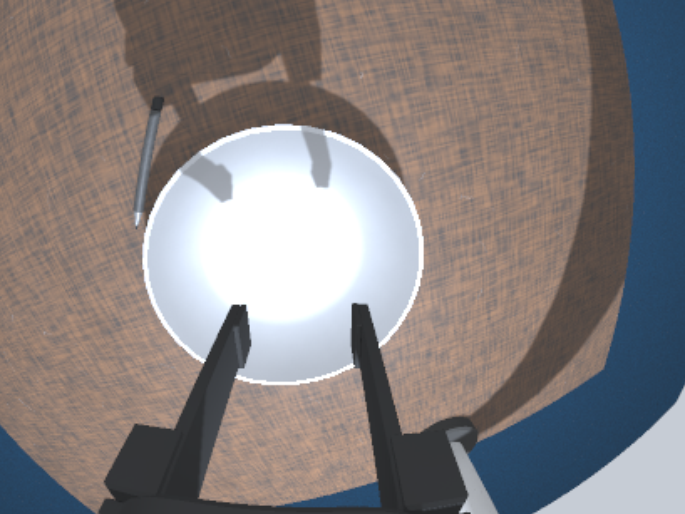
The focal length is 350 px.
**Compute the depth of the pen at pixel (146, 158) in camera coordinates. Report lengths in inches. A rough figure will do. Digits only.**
8

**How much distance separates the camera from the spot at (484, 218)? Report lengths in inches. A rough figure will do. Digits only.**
11

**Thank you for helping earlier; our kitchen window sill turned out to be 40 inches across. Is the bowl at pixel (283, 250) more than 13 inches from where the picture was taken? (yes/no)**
No.

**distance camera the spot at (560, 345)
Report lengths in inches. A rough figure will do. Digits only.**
15

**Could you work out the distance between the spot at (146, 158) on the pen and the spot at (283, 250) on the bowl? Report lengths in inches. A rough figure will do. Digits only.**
5

